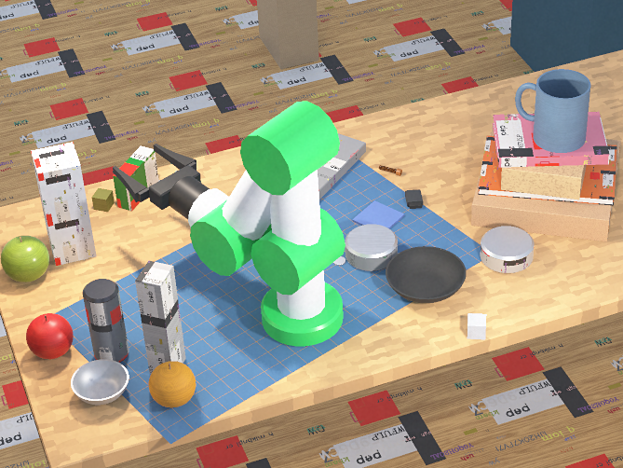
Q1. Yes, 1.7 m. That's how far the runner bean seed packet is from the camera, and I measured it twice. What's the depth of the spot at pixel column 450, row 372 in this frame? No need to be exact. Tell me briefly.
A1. I'd say 3.4 m.

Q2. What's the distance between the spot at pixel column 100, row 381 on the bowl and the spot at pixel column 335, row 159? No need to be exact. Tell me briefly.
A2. The distance is about 0.6 m.

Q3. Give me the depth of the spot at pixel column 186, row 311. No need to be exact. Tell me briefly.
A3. Roughly 2.3 m from the viewpoint.

